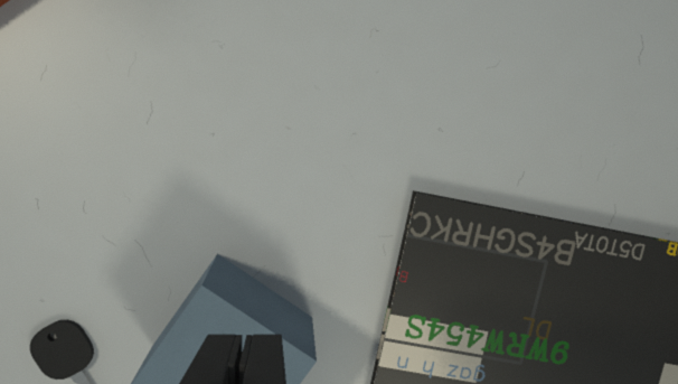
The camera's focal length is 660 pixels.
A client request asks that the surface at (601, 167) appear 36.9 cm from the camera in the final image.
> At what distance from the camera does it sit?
30.1 cm
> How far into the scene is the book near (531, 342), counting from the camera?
29.9 cm
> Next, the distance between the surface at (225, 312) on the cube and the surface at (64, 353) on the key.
9.7 cm
